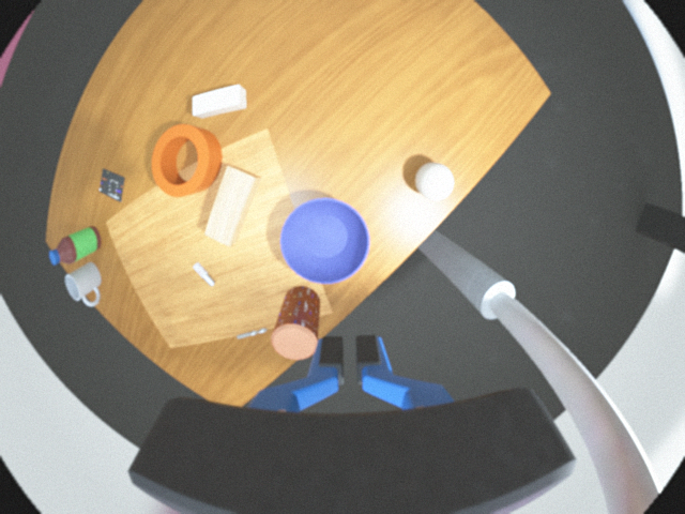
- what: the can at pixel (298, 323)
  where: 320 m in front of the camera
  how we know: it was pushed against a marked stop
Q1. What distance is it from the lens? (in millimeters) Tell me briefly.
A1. Roughly 317 mm. The 320 m figure must have the wrong number or unit.

